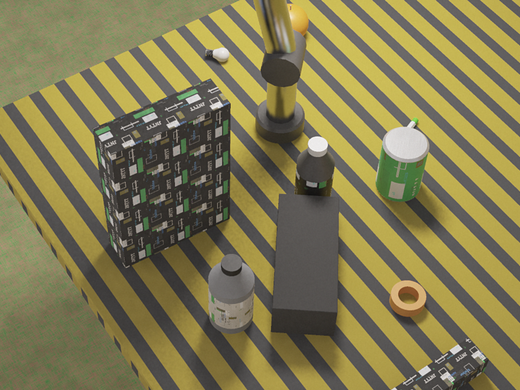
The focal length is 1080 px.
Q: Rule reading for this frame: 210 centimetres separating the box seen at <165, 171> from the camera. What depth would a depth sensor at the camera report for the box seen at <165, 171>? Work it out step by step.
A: Distance from the camera ≈ 210.0 cm (as stated)
So the depth is 210.0 cm.
